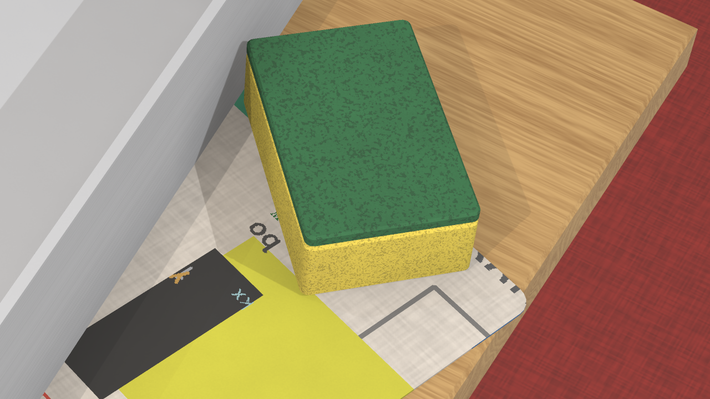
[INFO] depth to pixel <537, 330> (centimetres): 183.9
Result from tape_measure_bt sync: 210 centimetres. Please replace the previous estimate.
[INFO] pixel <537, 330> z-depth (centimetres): 210
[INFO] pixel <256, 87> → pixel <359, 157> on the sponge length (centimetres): 6.9
